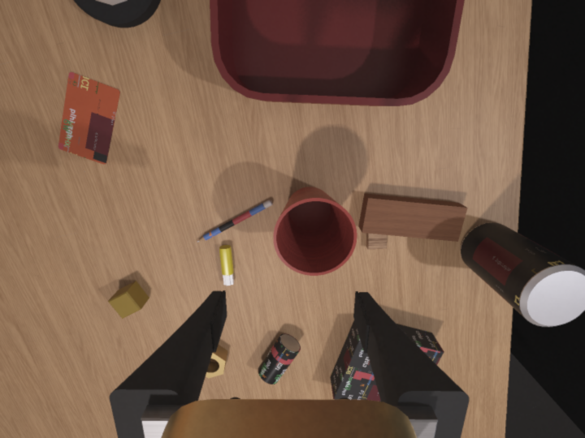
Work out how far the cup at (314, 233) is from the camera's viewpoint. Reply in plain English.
Estimated at 397 mm.

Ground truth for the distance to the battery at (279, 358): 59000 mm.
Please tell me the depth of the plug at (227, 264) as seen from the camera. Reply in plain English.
411 mm.

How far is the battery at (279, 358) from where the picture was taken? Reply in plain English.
I think there's been a mix-up: it looks like 435 mm, not 59000 mm.

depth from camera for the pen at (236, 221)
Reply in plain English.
About 399 mm.

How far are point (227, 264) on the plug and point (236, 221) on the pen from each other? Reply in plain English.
Around 58 mm.

